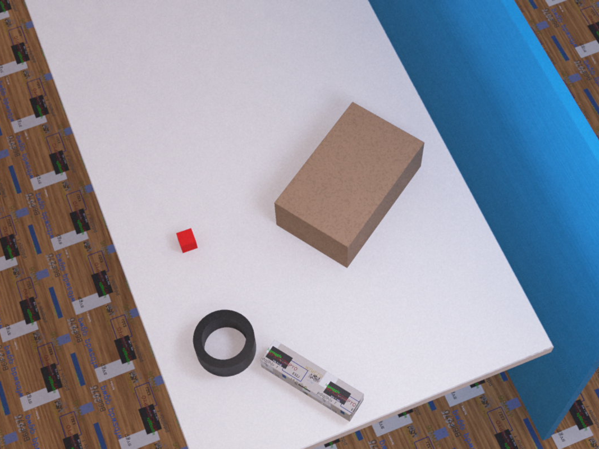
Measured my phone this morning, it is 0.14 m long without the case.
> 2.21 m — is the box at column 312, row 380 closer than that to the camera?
yep
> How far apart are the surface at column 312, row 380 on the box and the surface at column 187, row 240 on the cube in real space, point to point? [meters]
0.35
